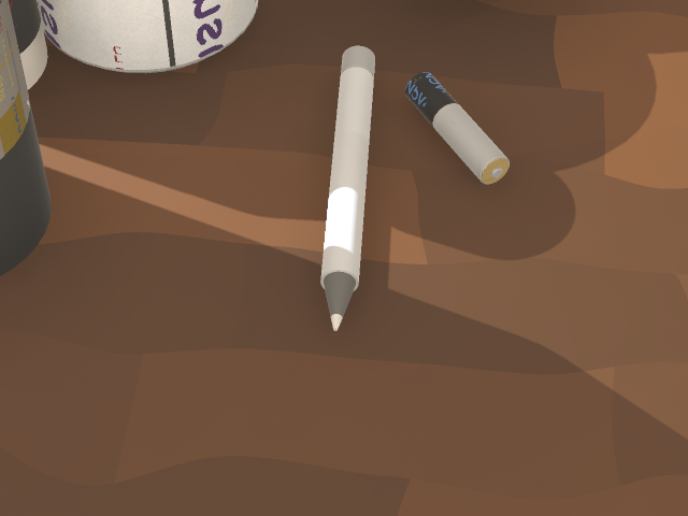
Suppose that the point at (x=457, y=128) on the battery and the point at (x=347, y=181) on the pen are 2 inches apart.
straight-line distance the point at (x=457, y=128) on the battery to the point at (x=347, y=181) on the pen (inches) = 2
